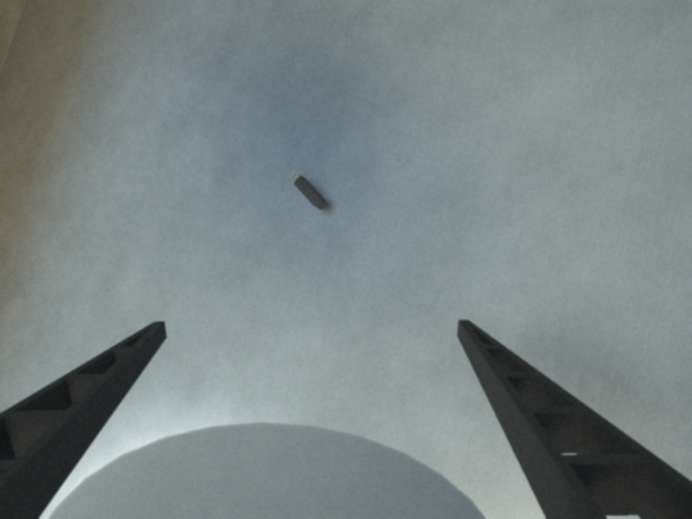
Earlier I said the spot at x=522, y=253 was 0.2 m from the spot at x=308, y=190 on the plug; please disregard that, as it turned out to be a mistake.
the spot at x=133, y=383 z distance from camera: 0.131 m
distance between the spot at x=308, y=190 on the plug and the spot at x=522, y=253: 0.196 m
